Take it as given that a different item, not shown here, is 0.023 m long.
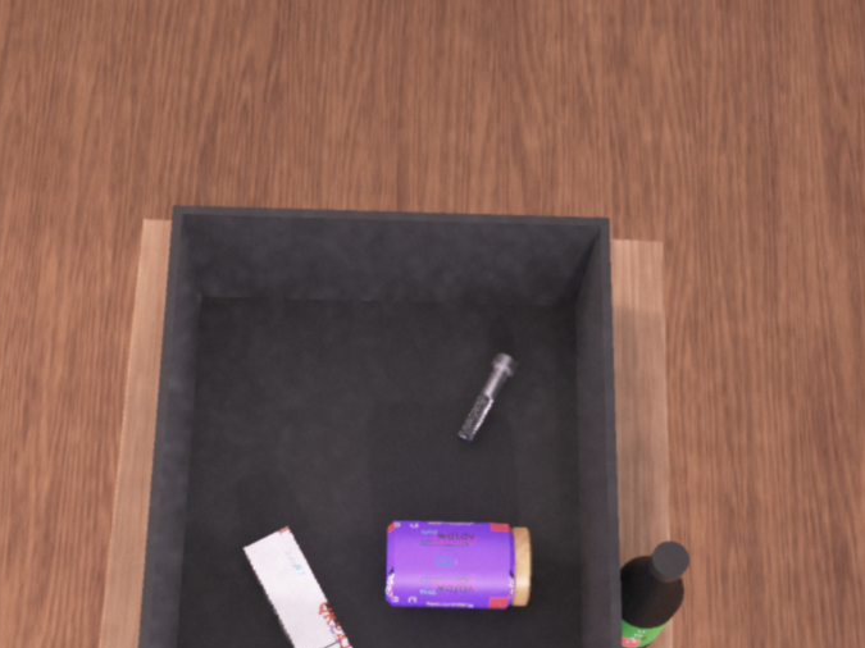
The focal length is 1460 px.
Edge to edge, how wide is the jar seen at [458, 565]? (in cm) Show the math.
Distance from the camera ≈ 134.1 cm
Edge pixels: (457, 607), (460, 523)
Span in pixels = √((460 − 457)² + (607 − 523)²) = 84 px
True span = distance from the camera × span in pixels ÷ focal length = 134.1 × 84 ÷ 1460 = 7.7 cm
